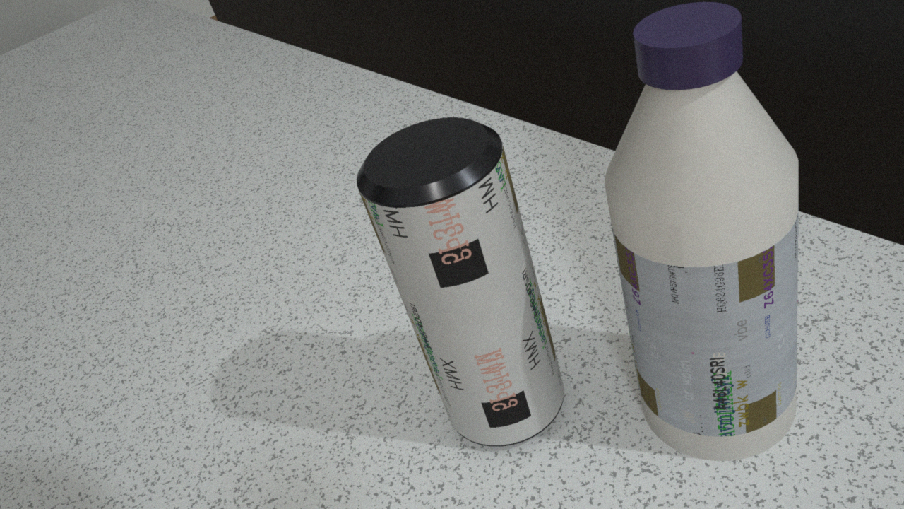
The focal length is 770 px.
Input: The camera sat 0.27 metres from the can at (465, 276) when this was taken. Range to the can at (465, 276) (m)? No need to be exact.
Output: 0.27
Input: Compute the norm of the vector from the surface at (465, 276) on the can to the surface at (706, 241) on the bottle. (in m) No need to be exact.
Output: 0.08
